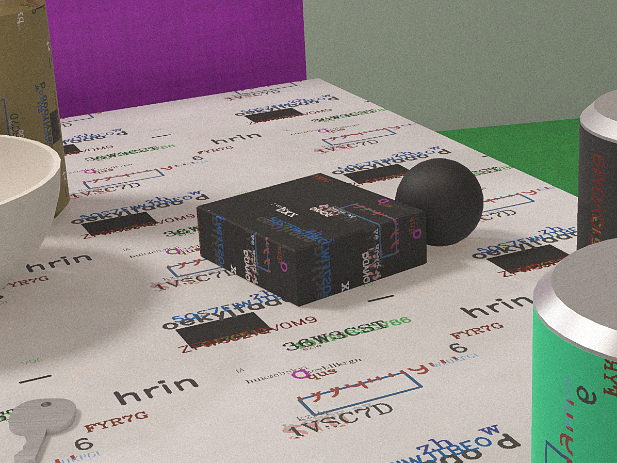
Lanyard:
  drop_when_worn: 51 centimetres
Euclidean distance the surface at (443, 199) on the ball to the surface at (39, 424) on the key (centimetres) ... 22
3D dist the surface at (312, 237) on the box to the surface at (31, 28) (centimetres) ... 19
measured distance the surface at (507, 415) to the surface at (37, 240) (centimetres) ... 23
